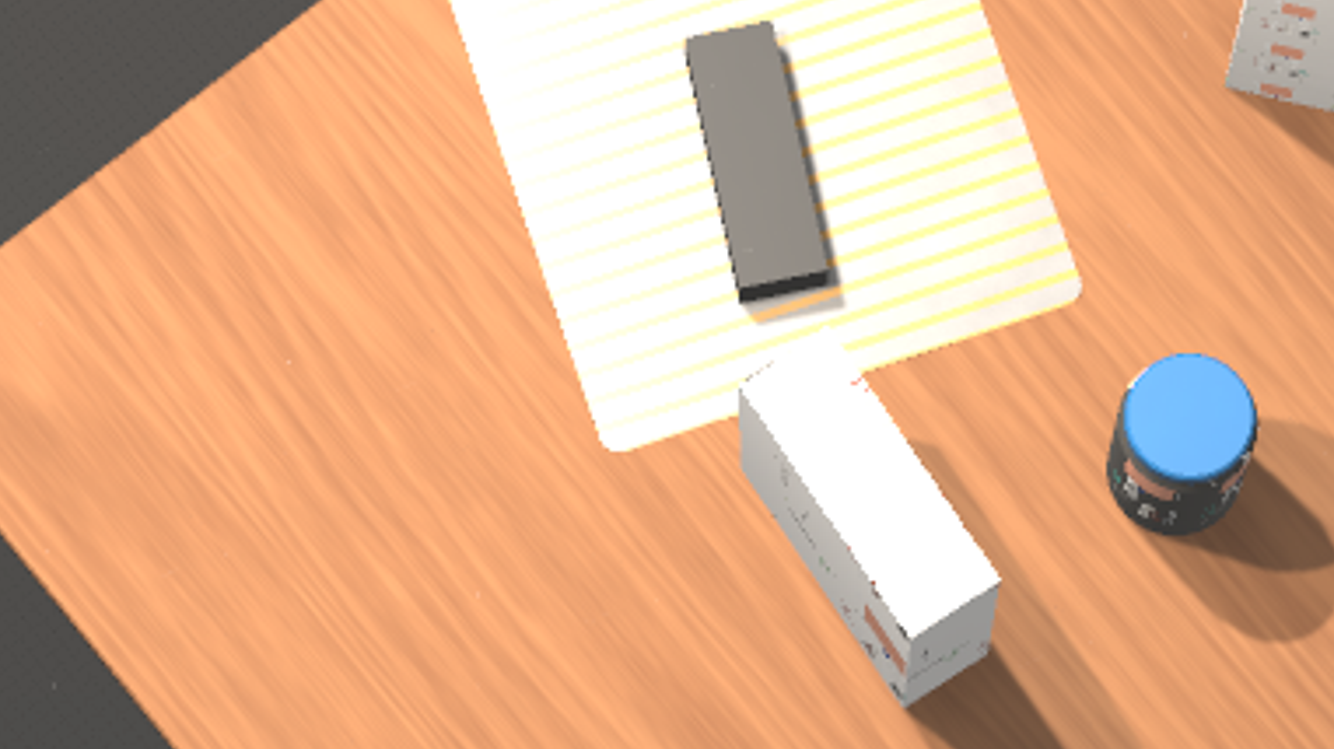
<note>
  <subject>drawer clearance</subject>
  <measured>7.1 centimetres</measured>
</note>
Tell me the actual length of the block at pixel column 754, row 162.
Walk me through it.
Depth ~ 375.0 cm
Endpoints: (726, 28), (784, 291)
Size in the image = sqrt((784 - 726)**2 + (291 - 28)**2) = 269 px
Focal length ~ 6370 px
Real size = depth * size in the image / focal length = 375.0 * 269 / 6370 = 15.8 cm
